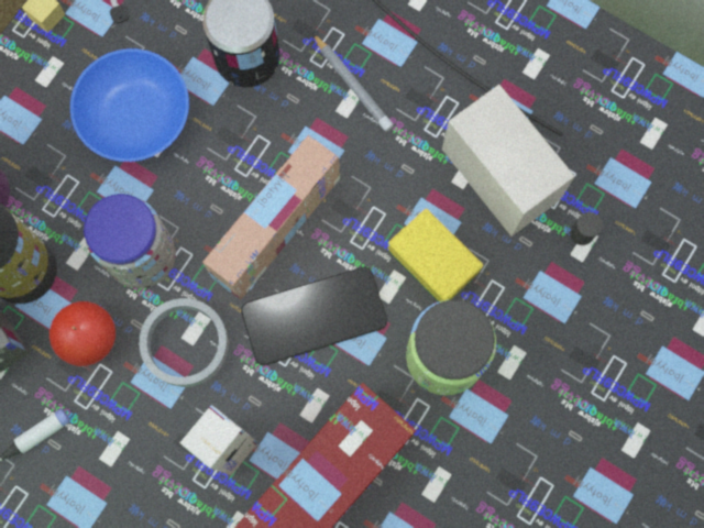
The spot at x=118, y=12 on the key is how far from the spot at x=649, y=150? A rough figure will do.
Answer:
The segment joining the spot at x=118, y=12 on the key and the spot at x=649, y=150 has a length of 62 centimeters.
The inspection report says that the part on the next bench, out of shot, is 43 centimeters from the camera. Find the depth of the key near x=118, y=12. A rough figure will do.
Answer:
The distance from the camera to the key near x=118, y=12 is 134 centimeters.
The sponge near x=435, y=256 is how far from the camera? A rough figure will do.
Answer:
The camera is separated from the sponge near x=435, y=256 by 125 centimeters.
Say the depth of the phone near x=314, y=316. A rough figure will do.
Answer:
The phone near x=314, y=316 has a depth from the camera of 126 centimeters.
